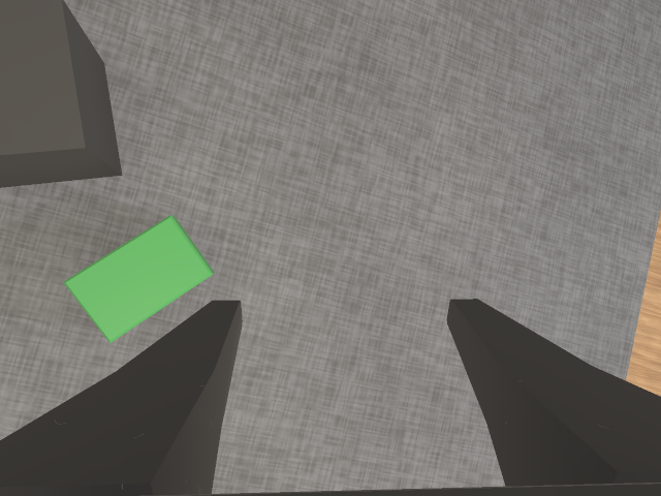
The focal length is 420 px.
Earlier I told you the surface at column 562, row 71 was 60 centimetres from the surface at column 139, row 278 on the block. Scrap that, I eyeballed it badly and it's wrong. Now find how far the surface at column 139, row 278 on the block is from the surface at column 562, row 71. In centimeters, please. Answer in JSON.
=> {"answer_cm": 30}
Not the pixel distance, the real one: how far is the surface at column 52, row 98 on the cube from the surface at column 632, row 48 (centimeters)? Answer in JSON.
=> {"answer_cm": 36}
